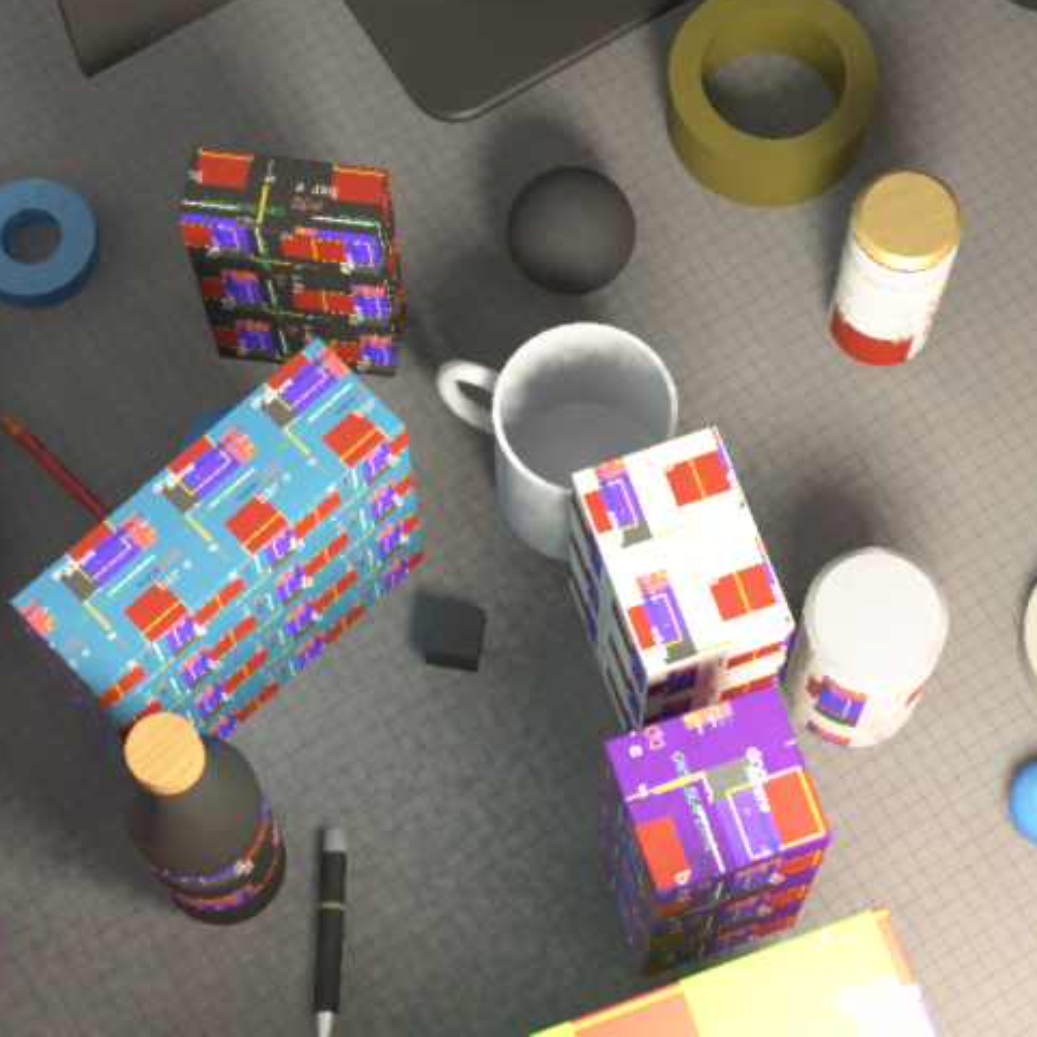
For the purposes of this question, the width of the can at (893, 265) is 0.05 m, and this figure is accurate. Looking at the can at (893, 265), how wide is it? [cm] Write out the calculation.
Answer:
True size = 5.0 cm (your figure)
No estimate is needed, so the answer is 5.0 cm.
